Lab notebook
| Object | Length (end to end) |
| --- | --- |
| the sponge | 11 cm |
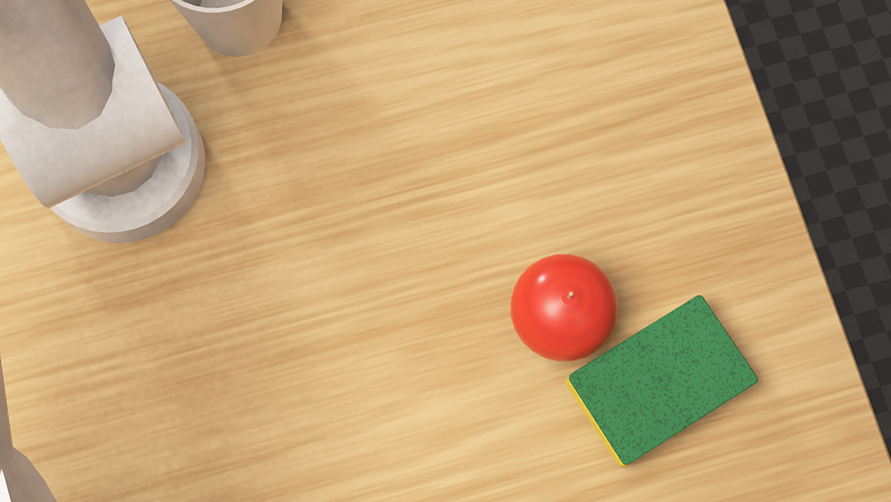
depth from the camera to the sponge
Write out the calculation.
Real size ≈ 11.0 cm (your figure)
Edges: (592, 424), (729, 336)
Apparent size = sqrt((729 - 592)^2 + (424 - 336)^2) = 163 px
Focal length ≈ 1260 px
Distance = focal length * real size / apparent size = 1260 * 11.0 / 163 = 85.0 cm
